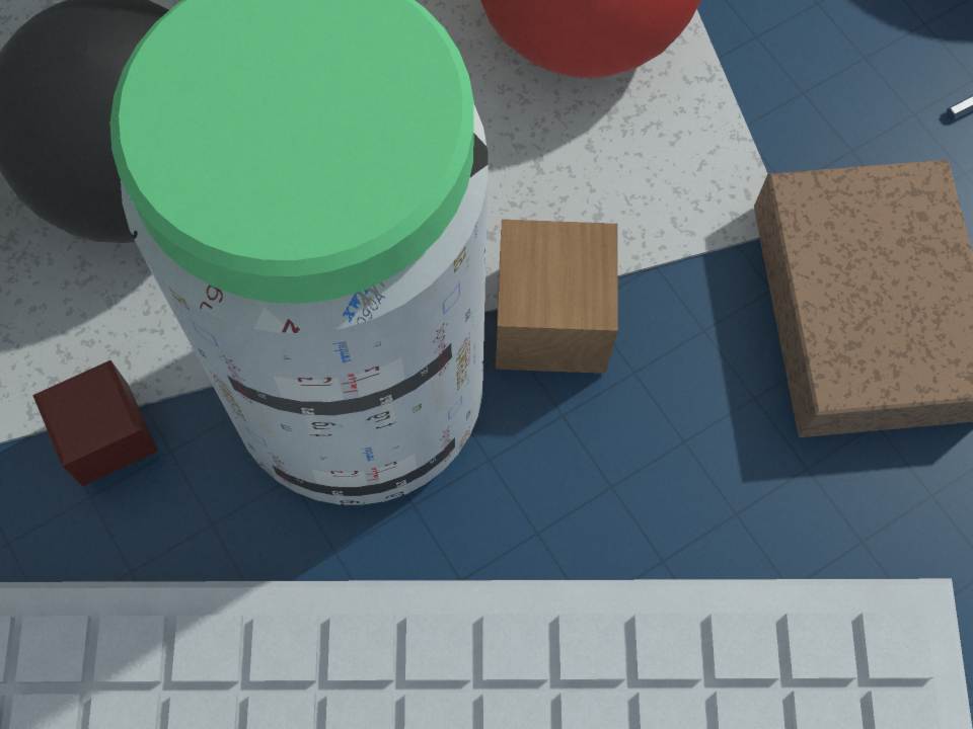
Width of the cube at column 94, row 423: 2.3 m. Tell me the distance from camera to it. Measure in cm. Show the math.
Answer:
2.3 m can't be right, so I'll go by the picture.
True span ~ 2.3 cm
Edge pixels: (52, 442), (136, 405)
Apparent span = sqrt((136 - 52)**2 + (442 - 405)**2) = 92 px
Focal length ~ 1280 px
Distance = focal length * true span / apparent span = 1280 * 2.3 / 92 = 32.0 cm
